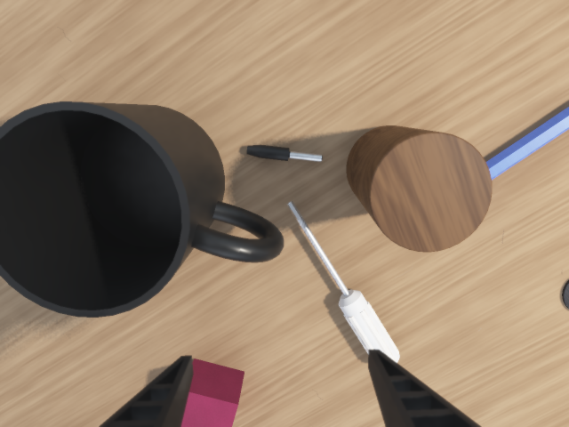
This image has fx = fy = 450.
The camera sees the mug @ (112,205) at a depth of 24.7 cm.
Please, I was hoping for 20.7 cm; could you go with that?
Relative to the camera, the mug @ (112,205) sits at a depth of 24.7 cm.
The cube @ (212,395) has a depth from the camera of 24.3 cm.
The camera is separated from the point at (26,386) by 27.8 cm.
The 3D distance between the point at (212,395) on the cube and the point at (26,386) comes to 12.6 cm.
